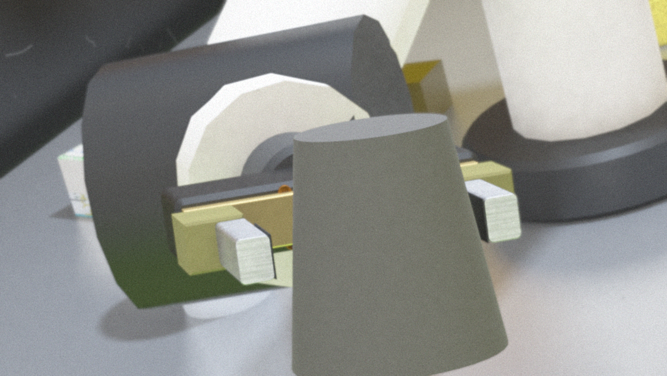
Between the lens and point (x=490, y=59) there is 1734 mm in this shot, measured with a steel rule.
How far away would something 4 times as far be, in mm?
6936 mm

